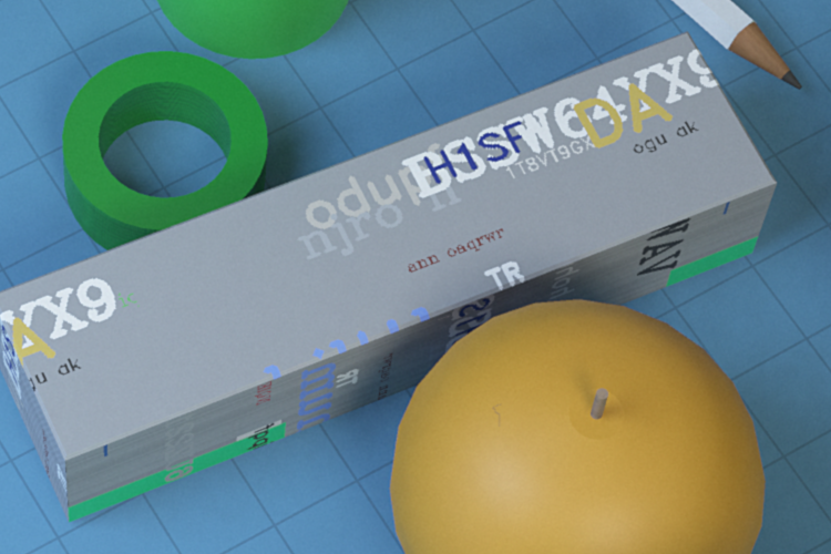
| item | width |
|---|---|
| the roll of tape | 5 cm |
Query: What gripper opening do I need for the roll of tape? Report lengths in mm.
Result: 50 mm
